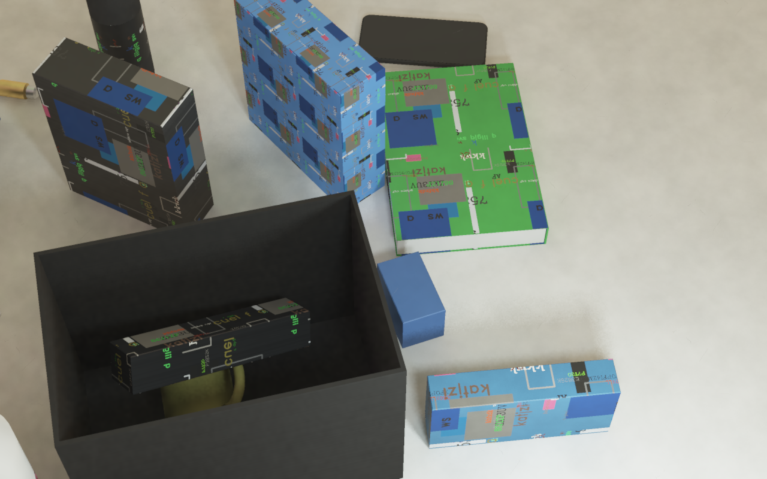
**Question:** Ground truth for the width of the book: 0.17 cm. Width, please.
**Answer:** It looks closer to 0.17 metres, so I'd double-check that 0.17 cm.

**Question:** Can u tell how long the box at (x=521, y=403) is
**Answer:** 0.19 metres.

